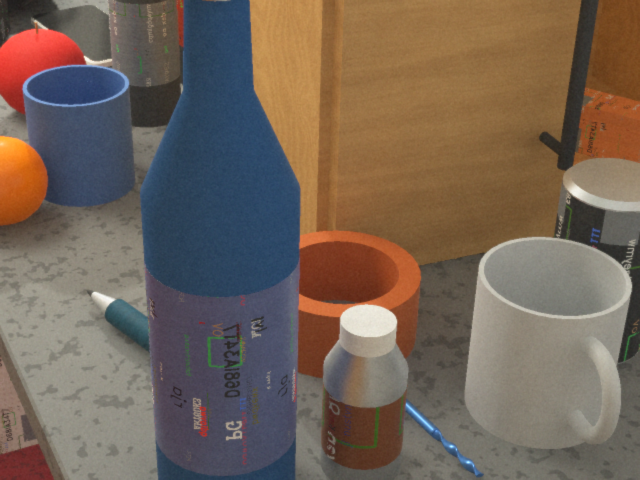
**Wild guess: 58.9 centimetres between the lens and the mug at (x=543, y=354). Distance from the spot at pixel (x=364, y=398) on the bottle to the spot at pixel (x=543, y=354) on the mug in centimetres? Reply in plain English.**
They're about 10.8 cm apart.

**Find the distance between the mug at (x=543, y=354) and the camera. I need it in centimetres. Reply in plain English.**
Close to 63.8 cm.

